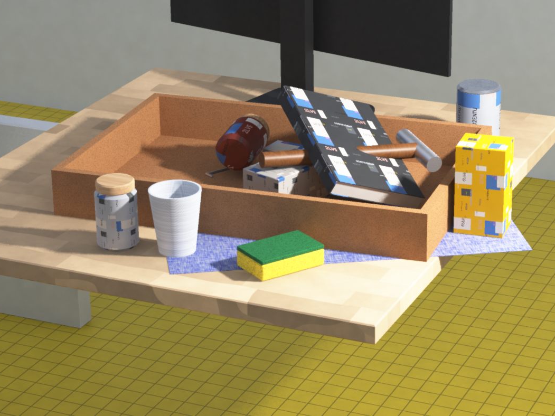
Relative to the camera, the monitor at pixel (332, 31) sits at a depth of 9.9 feet.
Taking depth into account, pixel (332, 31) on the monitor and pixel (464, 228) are 1.9 feet apart.
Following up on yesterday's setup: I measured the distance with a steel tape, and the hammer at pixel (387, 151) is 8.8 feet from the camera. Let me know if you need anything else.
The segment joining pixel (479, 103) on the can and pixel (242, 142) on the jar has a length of 1.3 feet.
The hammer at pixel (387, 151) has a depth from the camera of 8.8 feet.
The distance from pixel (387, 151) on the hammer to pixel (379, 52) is 1.1 feet.
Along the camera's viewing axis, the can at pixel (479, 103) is 9.4 feet out.
